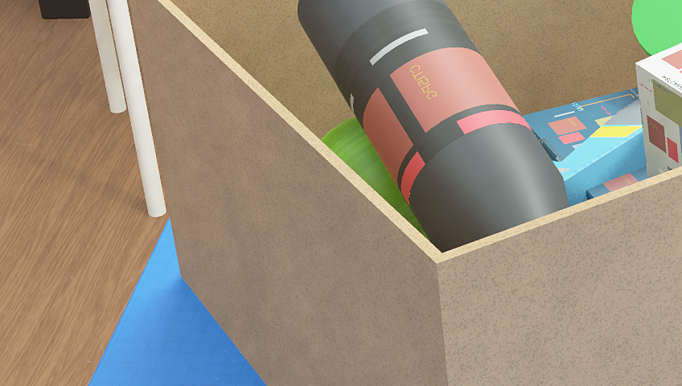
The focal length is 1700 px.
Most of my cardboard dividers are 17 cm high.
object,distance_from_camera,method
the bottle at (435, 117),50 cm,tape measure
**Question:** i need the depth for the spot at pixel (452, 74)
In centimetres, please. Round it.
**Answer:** about 51 cm

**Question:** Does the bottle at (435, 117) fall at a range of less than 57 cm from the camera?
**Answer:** yes

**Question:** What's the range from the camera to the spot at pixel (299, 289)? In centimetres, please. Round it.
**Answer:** about 50 cm

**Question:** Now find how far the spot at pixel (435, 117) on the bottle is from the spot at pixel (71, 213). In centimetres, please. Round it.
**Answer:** about 149 cm

